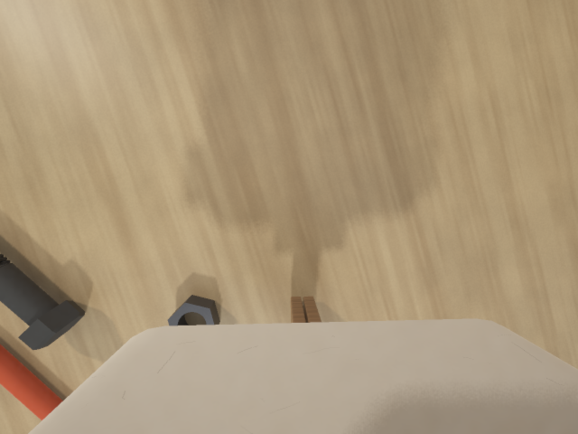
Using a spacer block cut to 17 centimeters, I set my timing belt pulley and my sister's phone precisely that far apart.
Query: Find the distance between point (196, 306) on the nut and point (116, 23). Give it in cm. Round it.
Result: 13 centimeters
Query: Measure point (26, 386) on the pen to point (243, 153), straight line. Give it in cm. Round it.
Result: 14 centimeters
